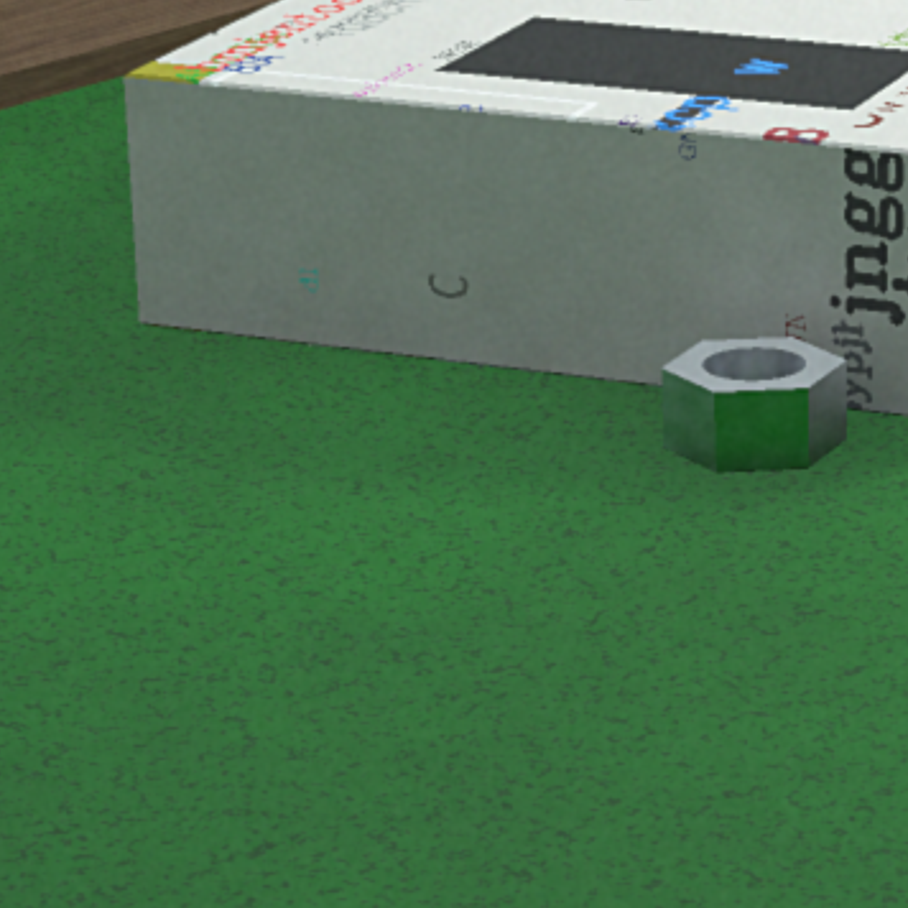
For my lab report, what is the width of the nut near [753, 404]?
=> 3.6 cm
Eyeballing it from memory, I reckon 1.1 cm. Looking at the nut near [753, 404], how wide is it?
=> 3.6 cm
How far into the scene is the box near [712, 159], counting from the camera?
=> 90.9 cm
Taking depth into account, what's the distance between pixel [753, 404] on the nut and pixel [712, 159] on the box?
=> 6 cm
